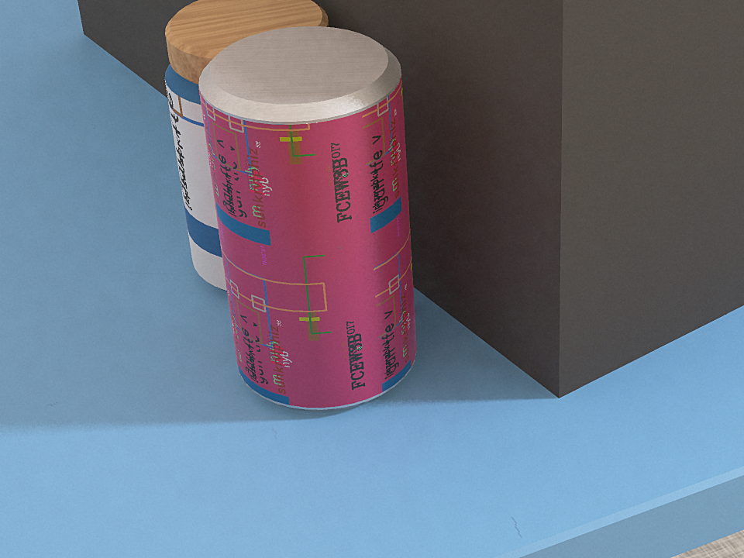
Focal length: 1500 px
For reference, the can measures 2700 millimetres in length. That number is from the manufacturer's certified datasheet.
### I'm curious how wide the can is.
approx. 64 millimetres

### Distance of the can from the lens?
approx. 483 millimetres

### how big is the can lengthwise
About 133 millimetres, going by the photo. Is 2700 millimetres a typo?

